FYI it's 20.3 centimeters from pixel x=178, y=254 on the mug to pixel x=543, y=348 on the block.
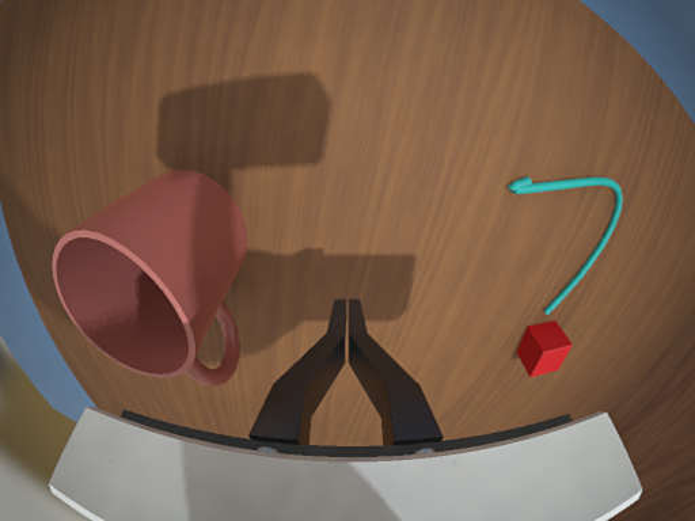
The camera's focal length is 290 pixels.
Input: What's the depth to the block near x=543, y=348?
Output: 15.3 centimeters
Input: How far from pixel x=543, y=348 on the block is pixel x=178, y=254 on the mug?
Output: 20.3 centimeters
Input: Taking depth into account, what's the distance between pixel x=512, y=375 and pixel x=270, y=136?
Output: 24.4 centimeters
